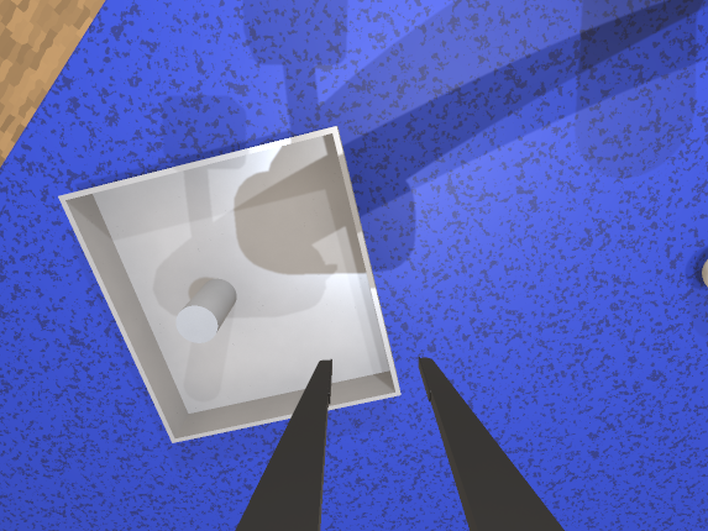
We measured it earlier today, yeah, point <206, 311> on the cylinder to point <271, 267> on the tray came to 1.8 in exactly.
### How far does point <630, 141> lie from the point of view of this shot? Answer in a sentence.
That's 8.5 in.

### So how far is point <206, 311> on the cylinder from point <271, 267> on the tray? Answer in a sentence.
You said it's 1.8 in.

